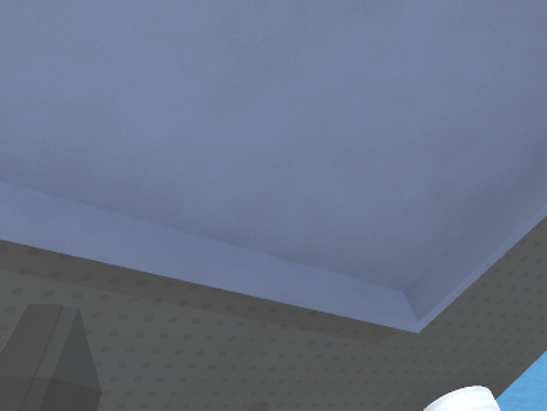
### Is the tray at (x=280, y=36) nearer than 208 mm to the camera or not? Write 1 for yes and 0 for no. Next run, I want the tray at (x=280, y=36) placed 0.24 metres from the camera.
1

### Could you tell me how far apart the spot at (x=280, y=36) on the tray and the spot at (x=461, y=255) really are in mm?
121

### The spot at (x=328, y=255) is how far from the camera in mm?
244

